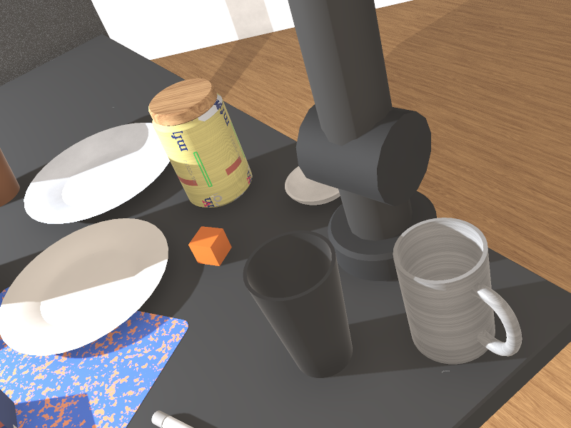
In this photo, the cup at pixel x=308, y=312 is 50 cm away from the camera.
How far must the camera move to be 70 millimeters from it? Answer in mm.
430 millimeters

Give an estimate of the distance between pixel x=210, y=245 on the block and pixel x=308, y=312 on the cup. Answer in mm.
253 millimeters

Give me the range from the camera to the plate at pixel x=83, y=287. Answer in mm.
777 millimeters

